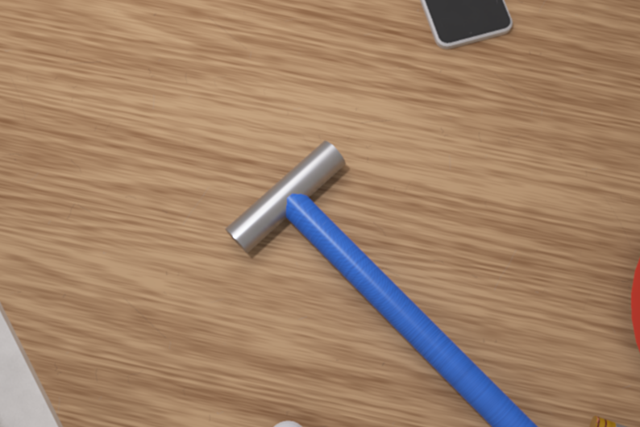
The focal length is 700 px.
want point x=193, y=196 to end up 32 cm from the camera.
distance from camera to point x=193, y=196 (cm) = 59.6
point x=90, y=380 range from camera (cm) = 55.5
